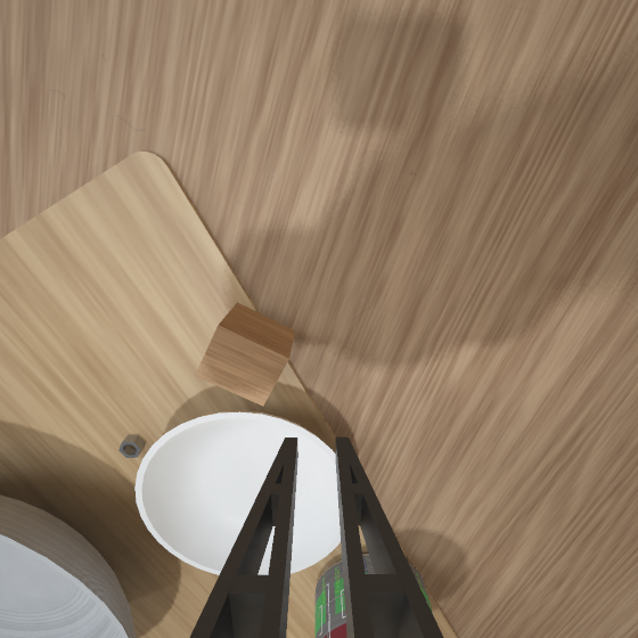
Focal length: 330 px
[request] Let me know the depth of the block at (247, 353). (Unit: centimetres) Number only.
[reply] 11.9
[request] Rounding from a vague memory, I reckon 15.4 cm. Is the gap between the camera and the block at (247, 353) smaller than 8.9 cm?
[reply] No.
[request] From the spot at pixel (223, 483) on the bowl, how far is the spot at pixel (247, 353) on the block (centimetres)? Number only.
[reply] 9.2
